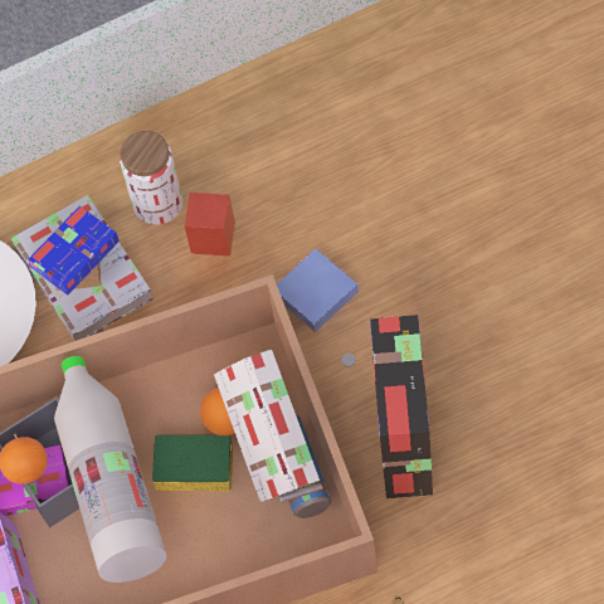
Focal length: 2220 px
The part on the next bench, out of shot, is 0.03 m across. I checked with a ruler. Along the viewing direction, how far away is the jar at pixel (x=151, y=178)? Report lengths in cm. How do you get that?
True size: about 6.9 cm
Opposite edges: (126, 183), (175, 171)
Apparent size = sqrt((175 - 126)^2 + (183 - 171)^2) = 50 px
Depth = focal length * true size / apparent size = 2220 * 6.9 / 50 = 306.4 cm
